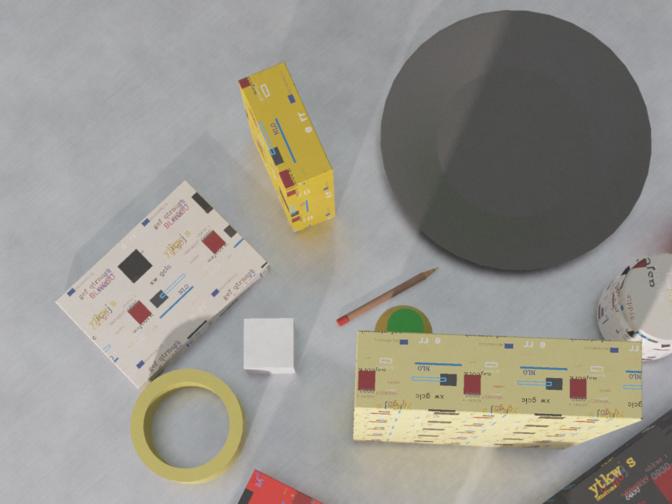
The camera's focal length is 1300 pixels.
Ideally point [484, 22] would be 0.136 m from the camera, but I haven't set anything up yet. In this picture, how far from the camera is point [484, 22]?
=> 1.252 m
